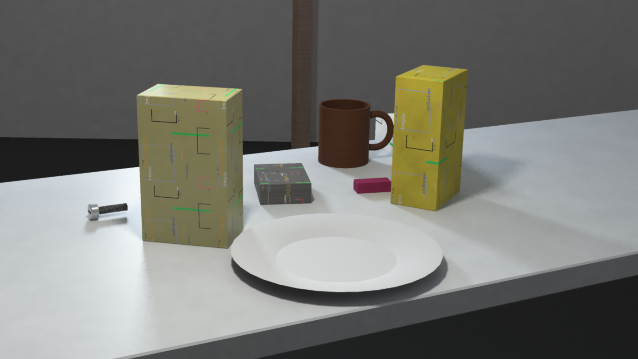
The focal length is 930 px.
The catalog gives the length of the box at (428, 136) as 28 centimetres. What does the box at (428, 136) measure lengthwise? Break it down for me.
Actual span = 28.0 cm, as given
There's nothing to calculate: the length is 28.0 cm.
